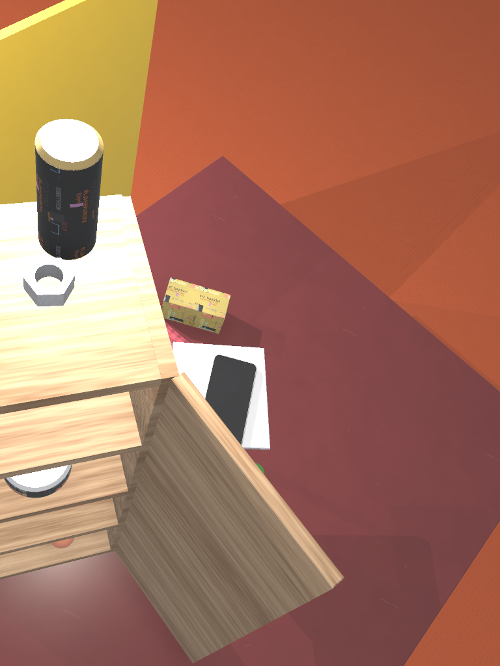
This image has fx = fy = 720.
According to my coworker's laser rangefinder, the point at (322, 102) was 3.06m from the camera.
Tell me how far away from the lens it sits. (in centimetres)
306

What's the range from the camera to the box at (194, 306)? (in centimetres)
143.6

